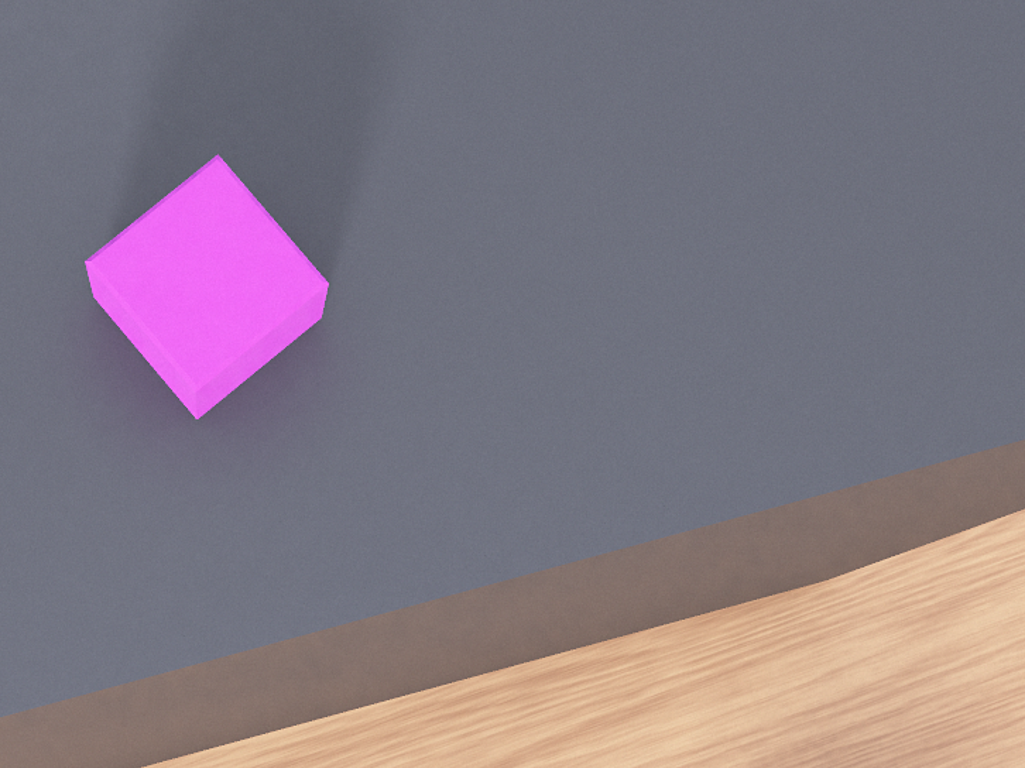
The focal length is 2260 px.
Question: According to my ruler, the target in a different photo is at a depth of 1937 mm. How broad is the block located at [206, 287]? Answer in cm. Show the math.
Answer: Depth ~ 28.8 cm
Edge pixels: (136, 345), (279, 226)
Size in pixels = sqrt((279 - 136)**2 + (345 - 226)**2) = 186 px
True size = depth * size in pixels / focal length = 28.8 * 186 / 2260 = 2.4 cm
